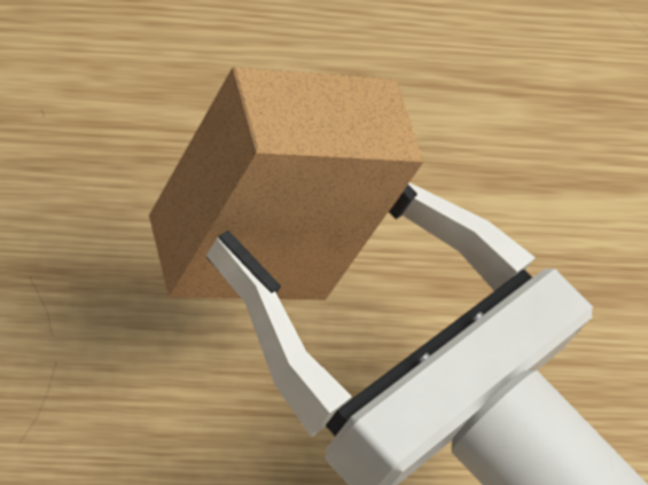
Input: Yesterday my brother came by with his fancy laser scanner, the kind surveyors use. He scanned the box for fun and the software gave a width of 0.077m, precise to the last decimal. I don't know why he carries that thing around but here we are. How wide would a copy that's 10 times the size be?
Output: 0.77m
